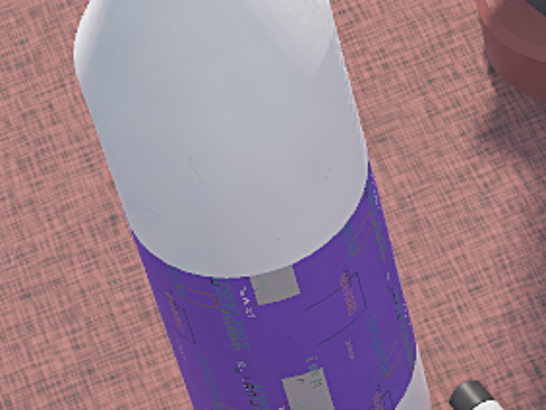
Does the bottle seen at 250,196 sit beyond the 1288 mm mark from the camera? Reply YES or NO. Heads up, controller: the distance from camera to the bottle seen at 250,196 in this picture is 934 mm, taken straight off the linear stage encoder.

NO.

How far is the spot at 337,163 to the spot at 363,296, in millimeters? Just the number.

57

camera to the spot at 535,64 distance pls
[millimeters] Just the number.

1120

